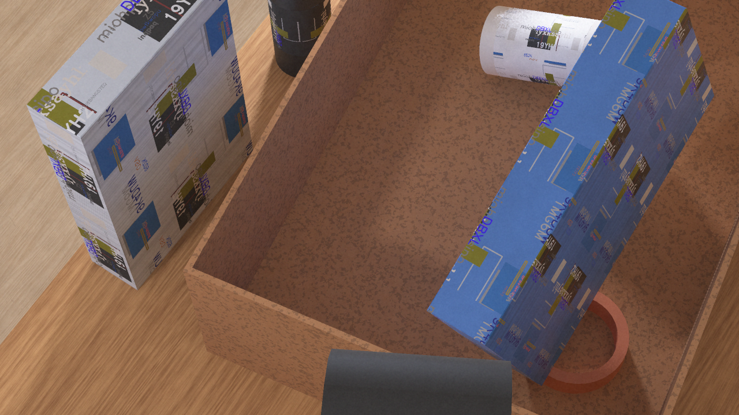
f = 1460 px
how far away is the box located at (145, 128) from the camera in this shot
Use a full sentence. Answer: Relative to the camera, the box located at (145, 128) sits at a depth of 120.3 cm.
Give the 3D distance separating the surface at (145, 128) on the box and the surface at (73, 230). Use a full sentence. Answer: From the surface at (145, 128) on the box to the surface at (73, 230) it is 116.1 cm.
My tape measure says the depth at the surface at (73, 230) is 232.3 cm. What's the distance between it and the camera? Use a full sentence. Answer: The surface at (73, 230) has a depth from the camera of 232.3 cm.
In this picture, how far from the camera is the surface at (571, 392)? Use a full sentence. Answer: Relative to the camera, the surface at (571, 392) sits at a depth of 130 cm.
